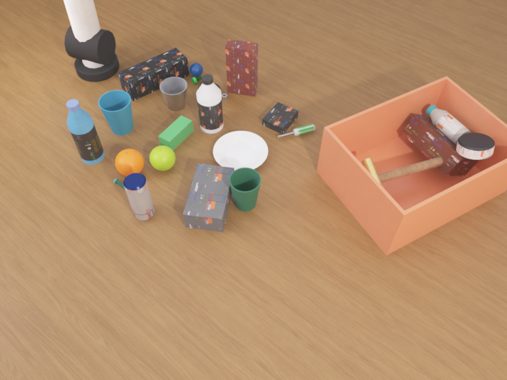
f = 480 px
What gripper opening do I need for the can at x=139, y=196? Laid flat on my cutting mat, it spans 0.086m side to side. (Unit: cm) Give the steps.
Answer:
Actual span ≈ 8.6 cm, as given
There's nothing to calculate: the width is 8.6 cm.
